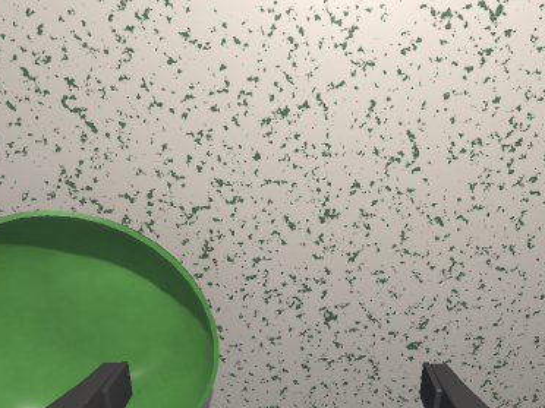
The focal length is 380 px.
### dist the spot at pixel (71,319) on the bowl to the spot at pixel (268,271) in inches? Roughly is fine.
Going straight from the spot at pixel (71,319) on the bowl to the spot at pixel (268,271) covers 5 inches.

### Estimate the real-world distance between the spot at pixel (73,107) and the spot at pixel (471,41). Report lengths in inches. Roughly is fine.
The straight-line distance between the spot at pixel (73,107) and the spot at pixel (471,41) is 9 inches.

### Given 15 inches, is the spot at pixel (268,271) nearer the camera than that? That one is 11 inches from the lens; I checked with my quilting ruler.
Yes.

